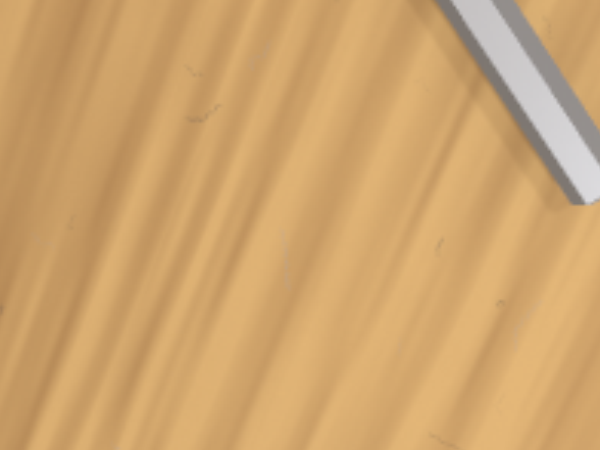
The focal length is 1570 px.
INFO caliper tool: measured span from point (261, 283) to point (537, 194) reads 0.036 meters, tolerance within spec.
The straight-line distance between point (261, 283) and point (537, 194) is 0.036 meters.
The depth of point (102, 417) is 0.205 meters.
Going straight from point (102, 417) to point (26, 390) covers 0.01 meters.
